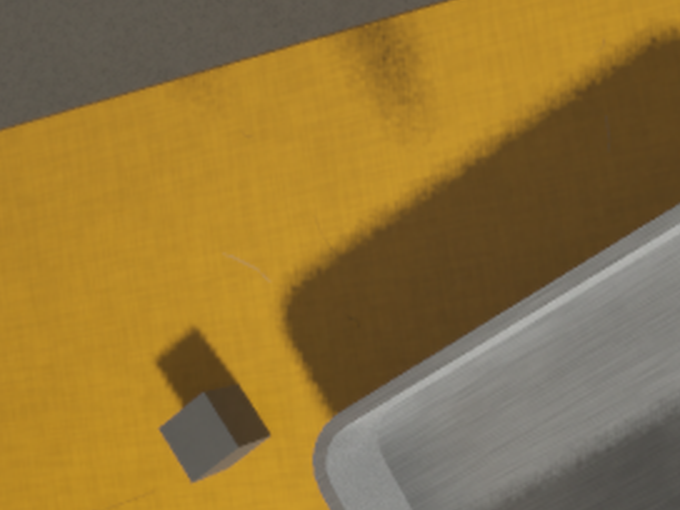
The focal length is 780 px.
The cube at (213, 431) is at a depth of 333mm.
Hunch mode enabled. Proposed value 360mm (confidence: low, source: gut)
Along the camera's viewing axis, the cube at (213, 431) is 333mm out.
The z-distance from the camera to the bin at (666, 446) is 281mm.
